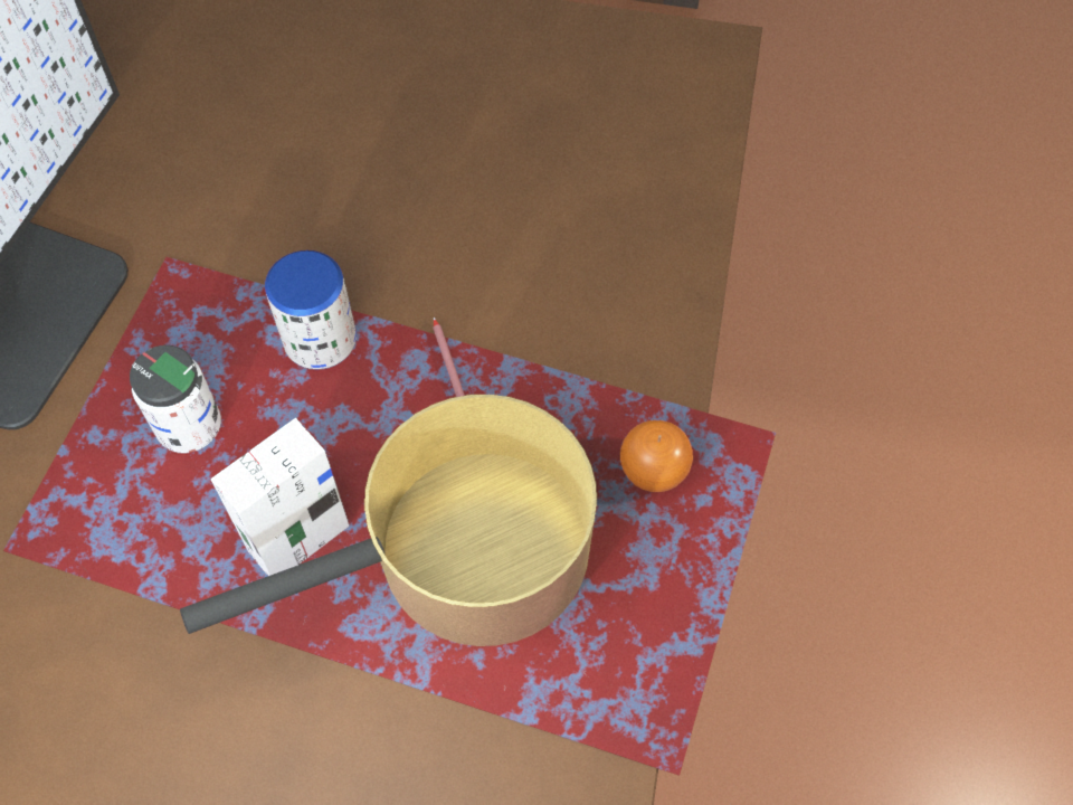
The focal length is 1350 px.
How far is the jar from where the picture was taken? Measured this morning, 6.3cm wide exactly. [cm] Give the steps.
Real size ≈ 6.3 cm (from the question)
Opposite edges: (143, 414), (206, 383)
Size in the image = √((206 - 143)² + (414 - 383)²) = 70 px
Depth = focal length × real size / size in the image = 1350 × 6.3 / 70 = 121.5 cm
